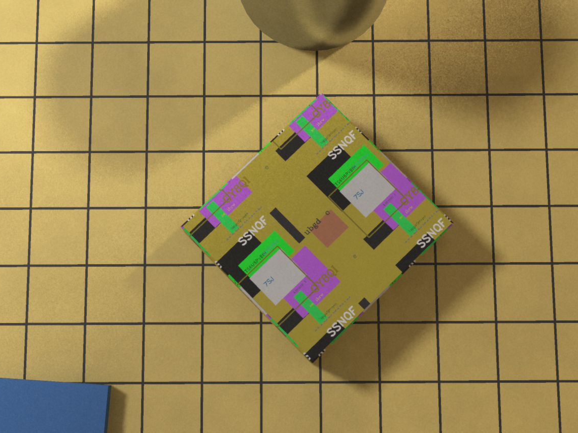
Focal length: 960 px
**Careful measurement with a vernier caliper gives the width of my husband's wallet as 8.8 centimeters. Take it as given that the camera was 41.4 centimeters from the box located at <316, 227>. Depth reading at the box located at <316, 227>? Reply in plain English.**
41.4 centimeters.

